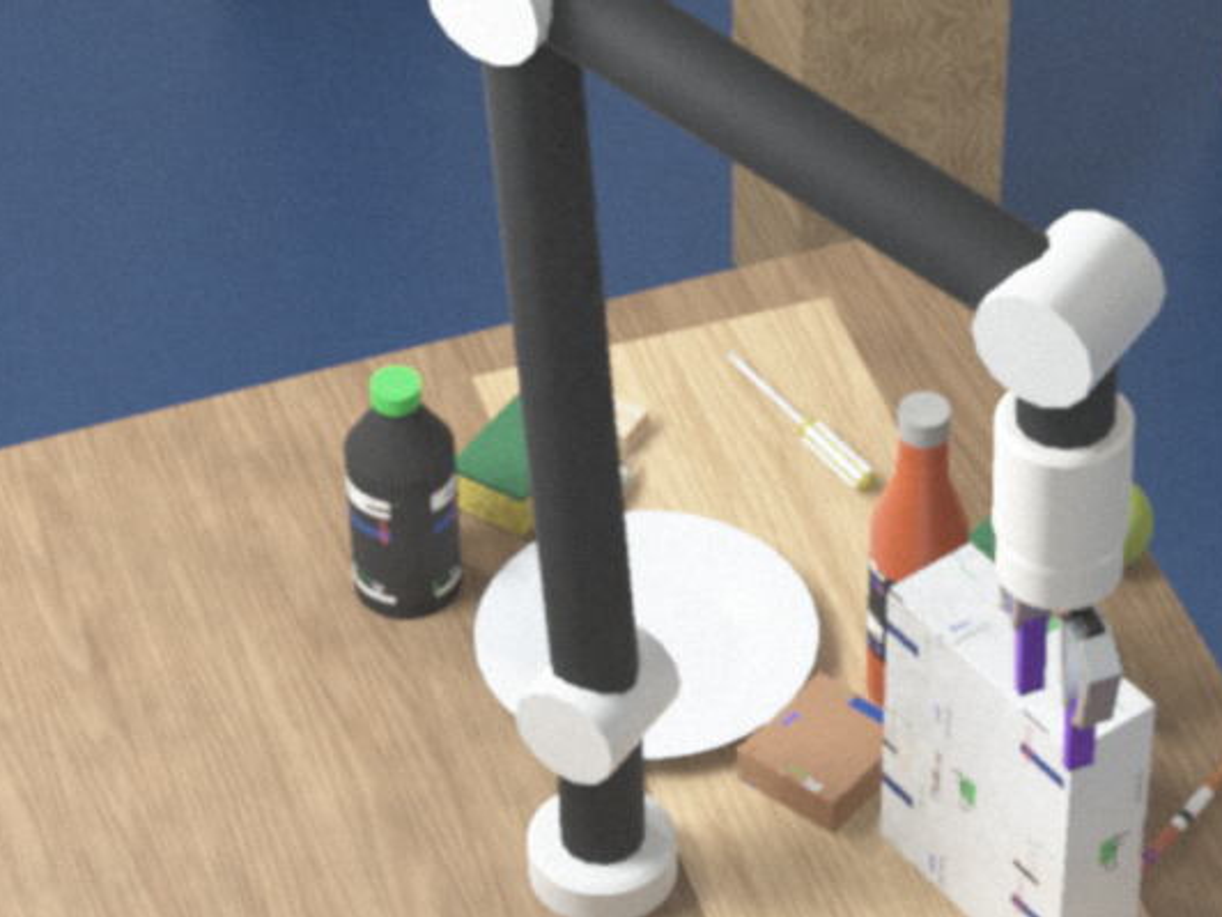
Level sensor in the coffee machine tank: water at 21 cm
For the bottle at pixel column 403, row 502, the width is 7 cm.
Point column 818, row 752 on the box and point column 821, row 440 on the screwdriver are 28 cm apart.
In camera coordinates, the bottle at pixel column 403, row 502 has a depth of 303 cm.
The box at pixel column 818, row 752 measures 8 cm across.
